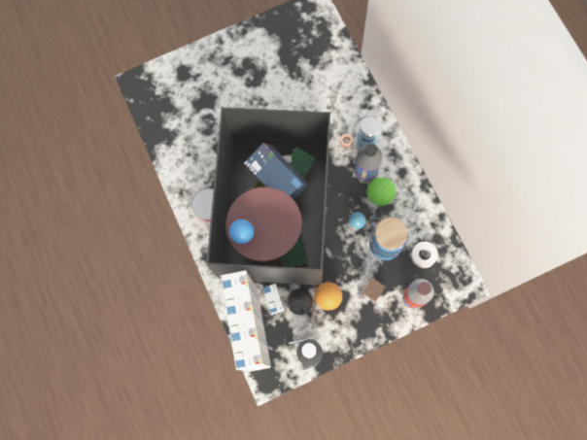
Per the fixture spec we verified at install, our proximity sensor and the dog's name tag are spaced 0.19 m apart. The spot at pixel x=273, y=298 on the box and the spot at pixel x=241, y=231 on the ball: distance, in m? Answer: 0.23 m
